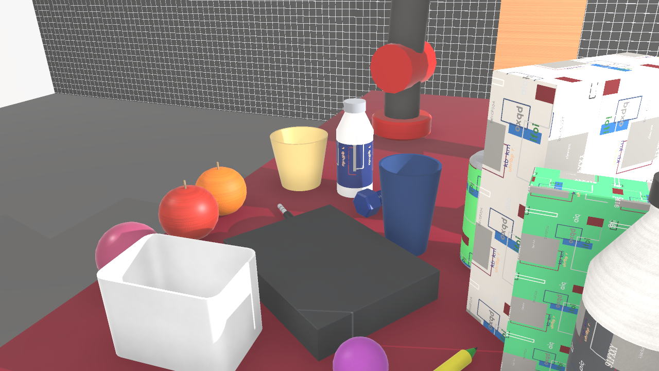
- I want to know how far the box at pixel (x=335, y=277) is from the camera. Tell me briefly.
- Seen from the camera, the box at pixel (x=335, y=277) lies at a depth of 469 millimeters.
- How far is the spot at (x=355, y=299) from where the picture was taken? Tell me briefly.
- The camera is separated from the spot at (x=355, y=299) by 439 millimeters.
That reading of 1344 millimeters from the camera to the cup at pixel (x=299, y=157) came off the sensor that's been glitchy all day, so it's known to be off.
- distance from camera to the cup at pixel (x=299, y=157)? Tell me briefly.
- The distance between the lens and the cup at pixel (x=299, y=157) is 703 millimeters.
